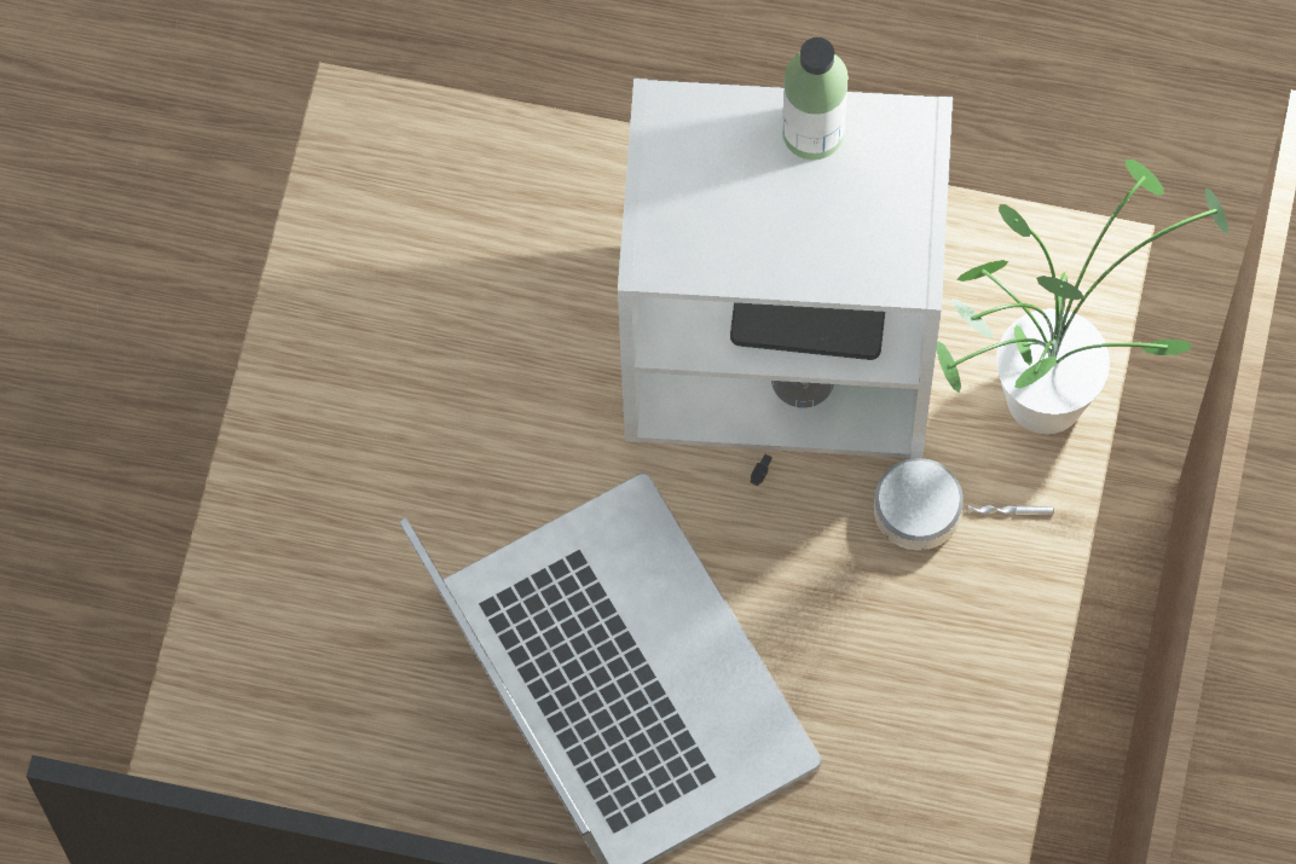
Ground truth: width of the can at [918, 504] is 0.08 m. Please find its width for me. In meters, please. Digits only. 0.08
